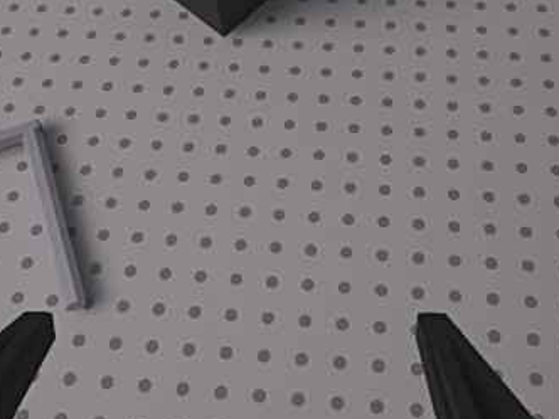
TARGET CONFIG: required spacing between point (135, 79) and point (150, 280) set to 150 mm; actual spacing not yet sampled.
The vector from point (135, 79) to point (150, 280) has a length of 86 mm.
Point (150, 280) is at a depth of 247 mm.
